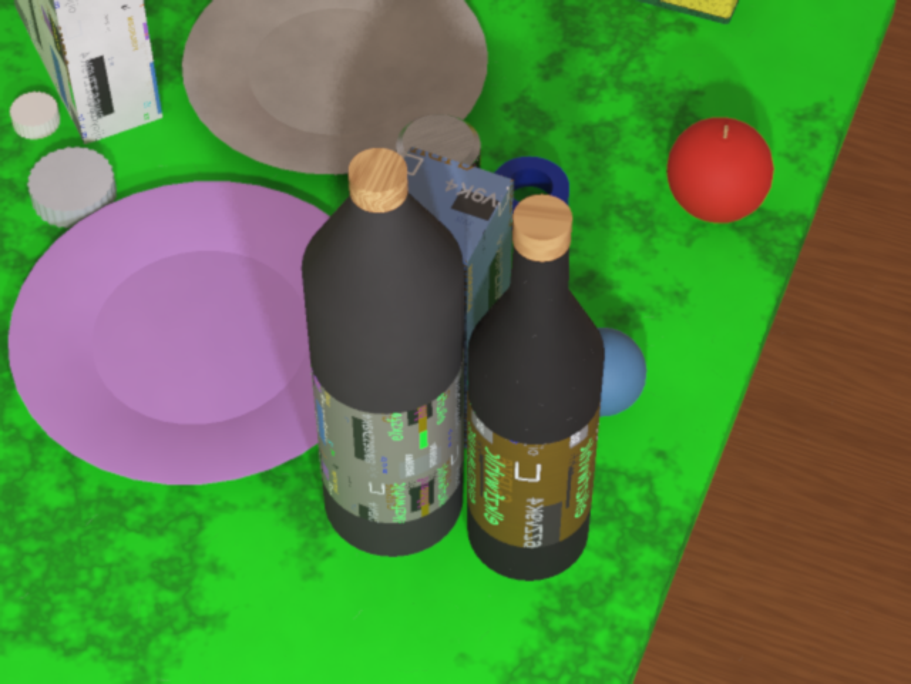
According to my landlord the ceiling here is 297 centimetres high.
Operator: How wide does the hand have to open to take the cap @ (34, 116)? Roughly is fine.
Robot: 3 centimetres.
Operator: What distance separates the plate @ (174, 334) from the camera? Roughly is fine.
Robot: 141 centimetres.
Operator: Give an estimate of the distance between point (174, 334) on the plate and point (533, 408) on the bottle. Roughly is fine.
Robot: 35 centimetres.
